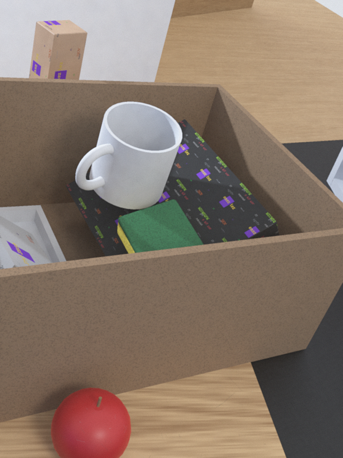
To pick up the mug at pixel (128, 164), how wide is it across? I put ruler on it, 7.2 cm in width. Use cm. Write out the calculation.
True span = 7.2 cm (as stated)
So the width is 7.2 cm.
